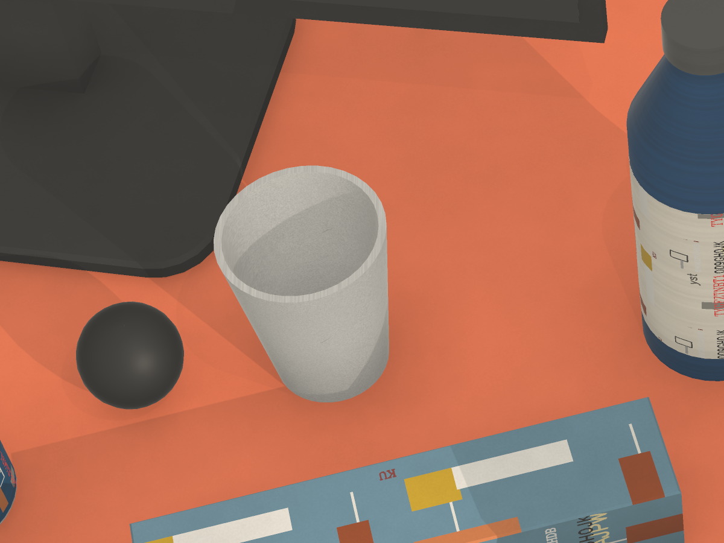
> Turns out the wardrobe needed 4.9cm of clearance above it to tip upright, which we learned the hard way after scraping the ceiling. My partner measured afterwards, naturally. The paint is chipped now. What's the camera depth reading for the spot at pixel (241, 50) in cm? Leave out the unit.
99.5
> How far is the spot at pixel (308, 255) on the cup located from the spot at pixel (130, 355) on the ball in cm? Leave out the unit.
8.2
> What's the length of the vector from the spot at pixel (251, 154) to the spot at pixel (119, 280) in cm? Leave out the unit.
8.4
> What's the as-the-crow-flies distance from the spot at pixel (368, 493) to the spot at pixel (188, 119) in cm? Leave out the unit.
23.6
